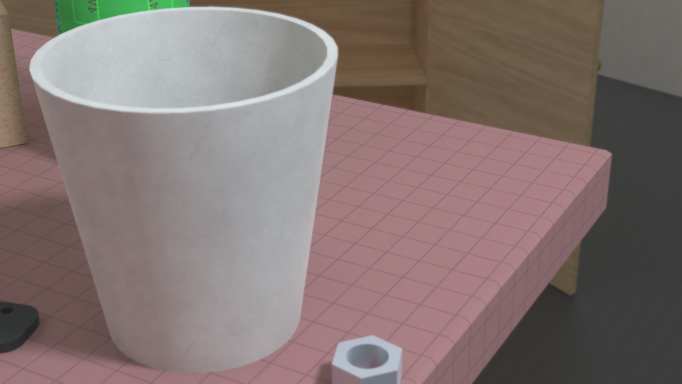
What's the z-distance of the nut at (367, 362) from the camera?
Approximately 34.5 centimetres.
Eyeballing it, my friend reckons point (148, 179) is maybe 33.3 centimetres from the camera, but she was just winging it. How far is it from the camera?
Around 30.6 centimetres.
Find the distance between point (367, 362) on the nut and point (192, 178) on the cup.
It comes to 8.3 centimetres.
